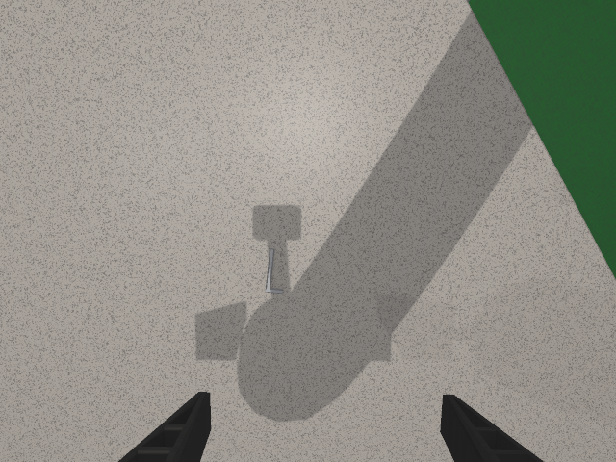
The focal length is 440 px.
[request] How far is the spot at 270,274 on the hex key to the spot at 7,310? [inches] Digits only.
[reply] 9.7
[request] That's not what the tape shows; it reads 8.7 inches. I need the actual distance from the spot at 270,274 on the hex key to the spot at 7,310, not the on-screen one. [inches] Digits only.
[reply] 8.7
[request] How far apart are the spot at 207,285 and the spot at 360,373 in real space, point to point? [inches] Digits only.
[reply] 6
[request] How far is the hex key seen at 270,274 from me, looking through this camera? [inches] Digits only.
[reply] 14.4
